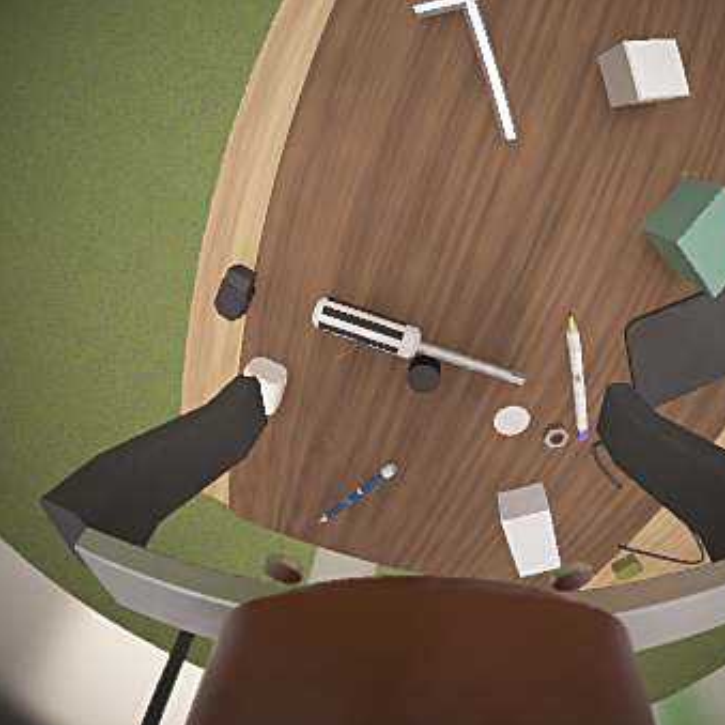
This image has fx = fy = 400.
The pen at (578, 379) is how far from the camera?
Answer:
0.231 m
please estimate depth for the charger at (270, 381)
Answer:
0.254 m
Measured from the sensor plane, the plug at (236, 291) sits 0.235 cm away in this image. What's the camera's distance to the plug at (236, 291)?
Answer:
About 0.235 m, going by the photo. Is 0.235 cm a typo?
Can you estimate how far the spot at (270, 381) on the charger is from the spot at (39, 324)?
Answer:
1.526 m
